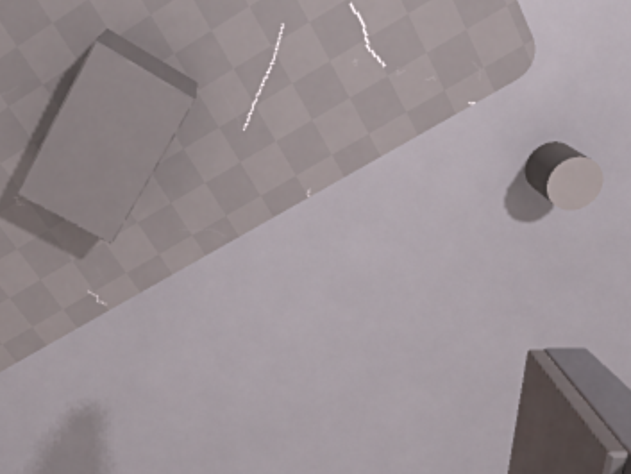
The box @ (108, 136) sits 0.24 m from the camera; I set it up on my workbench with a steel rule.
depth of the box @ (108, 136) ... 0.24 m
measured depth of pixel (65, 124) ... 0.237 m
